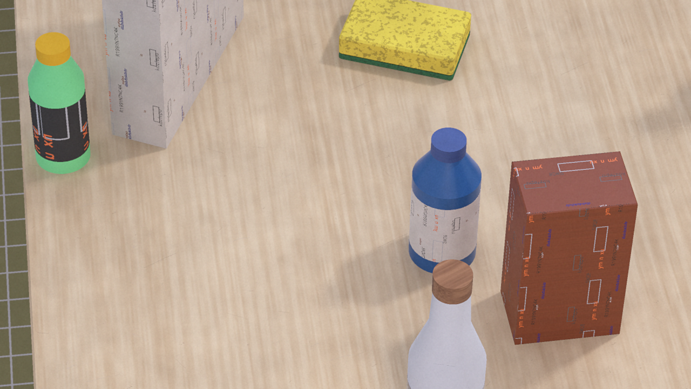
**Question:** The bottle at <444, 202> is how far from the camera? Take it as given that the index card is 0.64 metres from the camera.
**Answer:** I'd estimate 2.03 metres.

